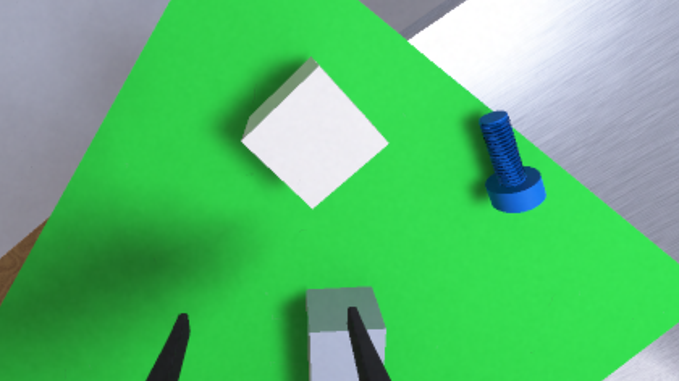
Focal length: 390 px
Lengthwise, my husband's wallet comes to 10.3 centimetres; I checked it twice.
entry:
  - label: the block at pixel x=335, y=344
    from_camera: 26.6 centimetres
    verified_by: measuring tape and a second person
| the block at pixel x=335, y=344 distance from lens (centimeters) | 26.6 |
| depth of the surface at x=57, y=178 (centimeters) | 117.2 |
